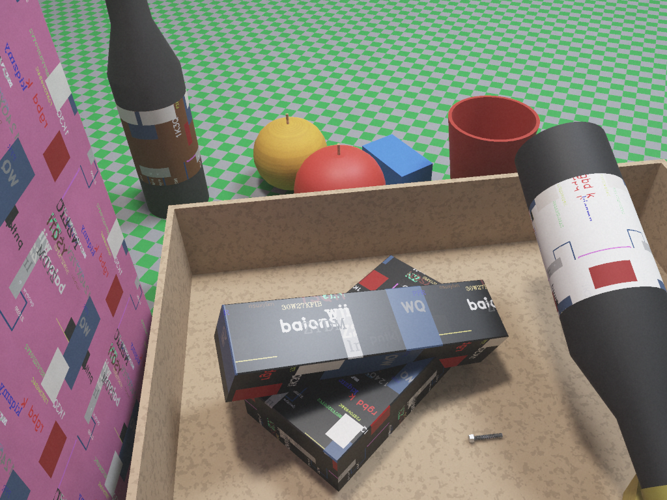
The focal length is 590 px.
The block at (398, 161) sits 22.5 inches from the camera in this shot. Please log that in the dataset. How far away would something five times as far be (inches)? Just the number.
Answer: 112.5
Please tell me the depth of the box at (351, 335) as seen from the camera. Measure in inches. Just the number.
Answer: 14.2
